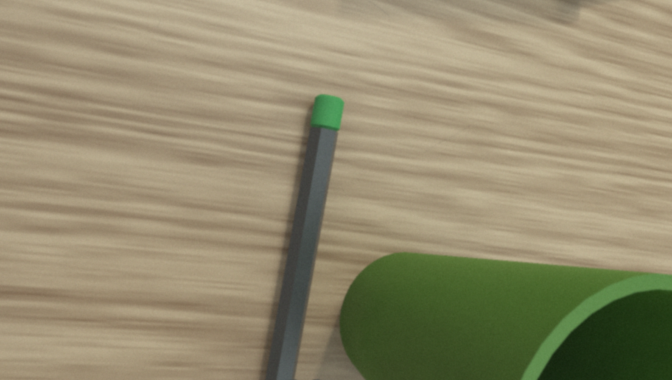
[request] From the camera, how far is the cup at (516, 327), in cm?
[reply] The camera is 11.6cm from the cup at (516, 327).
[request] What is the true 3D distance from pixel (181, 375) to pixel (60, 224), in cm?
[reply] approx 5.9cm
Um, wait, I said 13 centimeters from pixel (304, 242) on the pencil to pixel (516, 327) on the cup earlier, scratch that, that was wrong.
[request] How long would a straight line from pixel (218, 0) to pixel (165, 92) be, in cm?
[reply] Just about 3.4cm.
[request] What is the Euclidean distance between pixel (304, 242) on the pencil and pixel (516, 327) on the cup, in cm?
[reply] About 8.9cm, straight-line.
